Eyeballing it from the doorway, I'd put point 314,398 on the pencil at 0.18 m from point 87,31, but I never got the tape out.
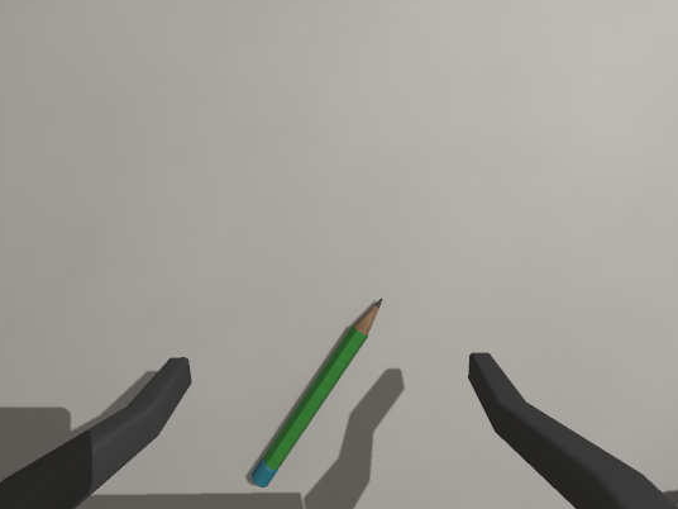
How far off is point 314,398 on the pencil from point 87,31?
Around 0.21 m
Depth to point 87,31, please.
Around 0.19 m
